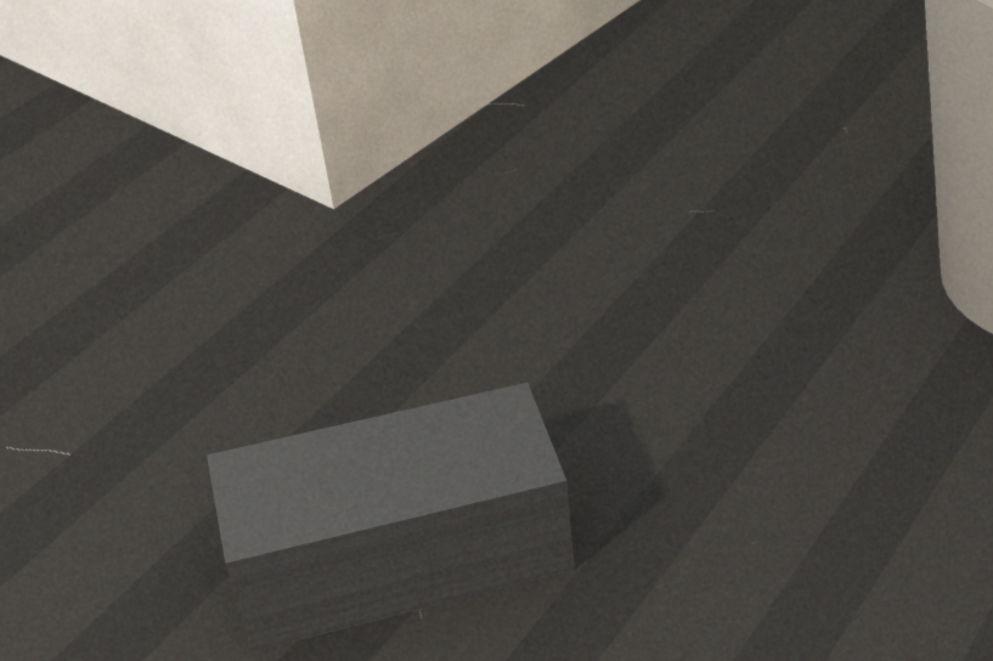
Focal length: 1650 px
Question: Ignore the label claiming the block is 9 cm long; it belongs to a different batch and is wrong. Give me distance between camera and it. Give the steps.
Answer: Physical span: about 6.5 cm
Endpoints: (224, 554), (561, 470)
Span in the image = sqrt((561 - 224)^2 + (554 - 470)^2) = 347 px
Depth = focal length * physical span / span in the image = 1650 * 6.5 / 347 = 30.9 cm
